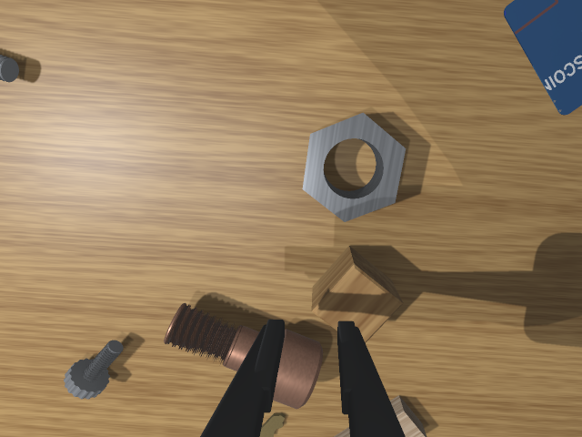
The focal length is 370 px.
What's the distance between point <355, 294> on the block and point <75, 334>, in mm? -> approx 145mm
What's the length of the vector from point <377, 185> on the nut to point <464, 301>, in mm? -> Just about 81mm.
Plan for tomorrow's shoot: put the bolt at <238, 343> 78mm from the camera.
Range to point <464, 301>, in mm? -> 179mm or so.
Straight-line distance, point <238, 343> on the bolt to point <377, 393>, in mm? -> Looks like 87mm.
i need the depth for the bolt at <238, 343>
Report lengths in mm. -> The depth is 167mm.
